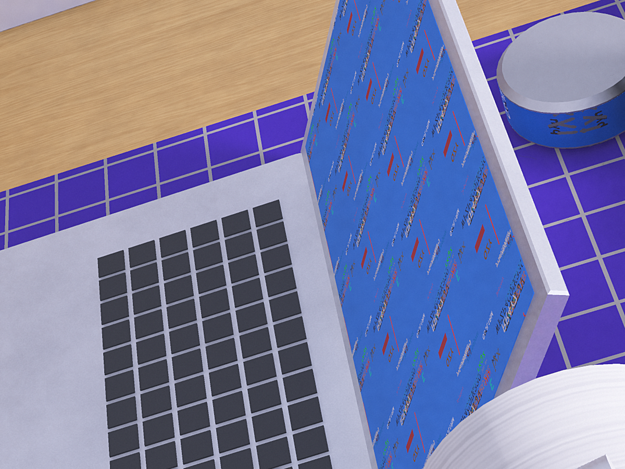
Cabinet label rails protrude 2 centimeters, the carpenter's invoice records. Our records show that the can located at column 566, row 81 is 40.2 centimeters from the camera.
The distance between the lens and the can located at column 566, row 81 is 40.2 centimeters.
